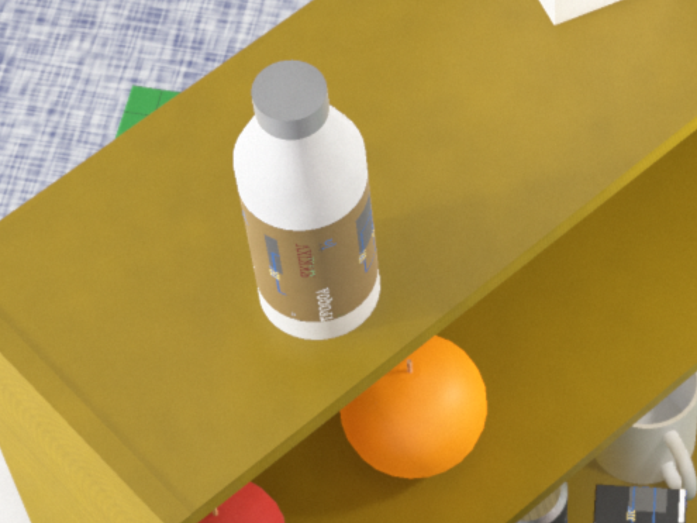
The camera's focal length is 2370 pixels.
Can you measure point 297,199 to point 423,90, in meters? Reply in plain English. A string stretched from point 297,199 to point 423,90 would measure 0.18 meters.
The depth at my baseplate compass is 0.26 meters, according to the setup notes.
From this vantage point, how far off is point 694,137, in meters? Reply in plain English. The z-distance from the camera to point 694,137 is 1.42 meters.
